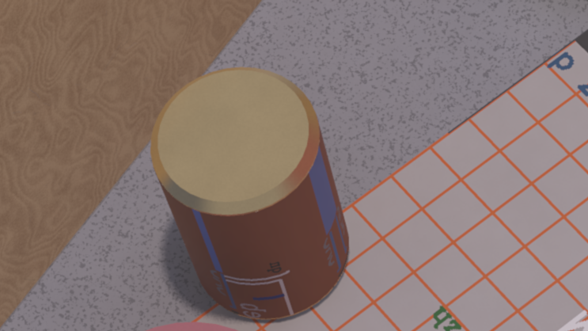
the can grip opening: 7.2 cm
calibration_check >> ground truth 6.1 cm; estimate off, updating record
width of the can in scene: 6.1 cm
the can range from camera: 83.1 cm
